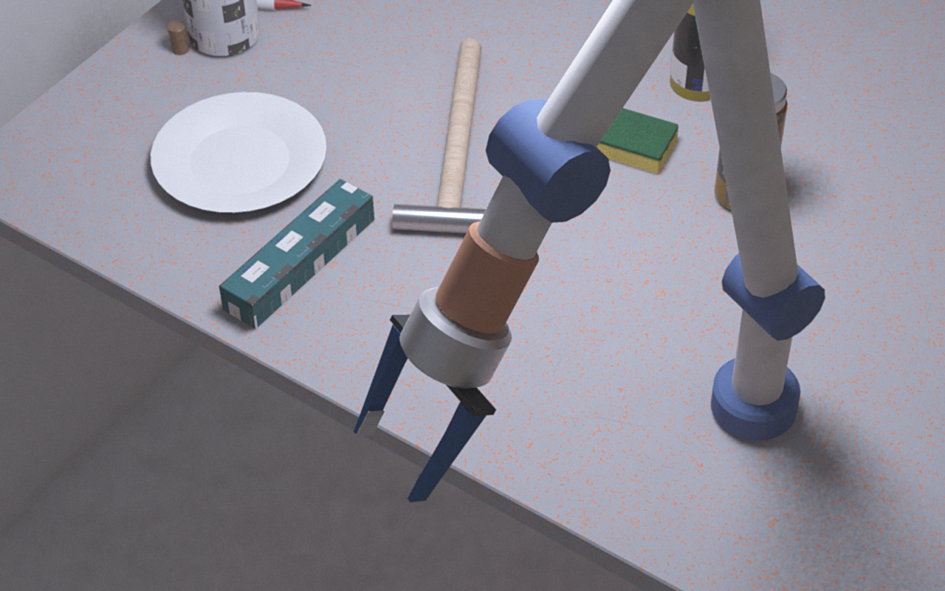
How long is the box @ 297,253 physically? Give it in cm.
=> 19 cm
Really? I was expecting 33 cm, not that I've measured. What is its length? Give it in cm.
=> 19 cm
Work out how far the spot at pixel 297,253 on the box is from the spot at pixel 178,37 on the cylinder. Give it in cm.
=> 38 cm
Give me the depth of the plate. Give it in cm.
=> 195 cm
